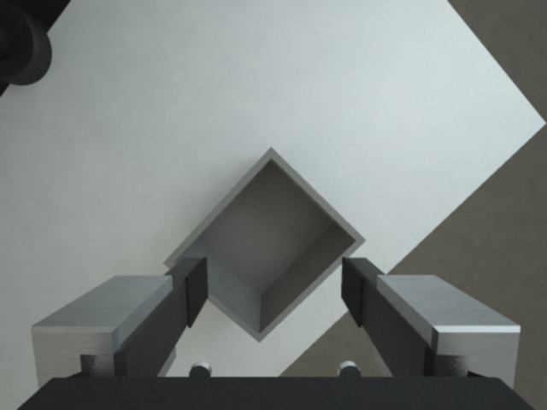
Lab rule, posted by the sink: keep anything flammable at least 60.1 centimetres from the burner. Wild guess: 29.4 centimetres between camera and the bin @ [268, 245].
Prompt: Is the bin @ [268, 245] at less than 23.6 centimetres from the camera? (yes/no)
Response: no

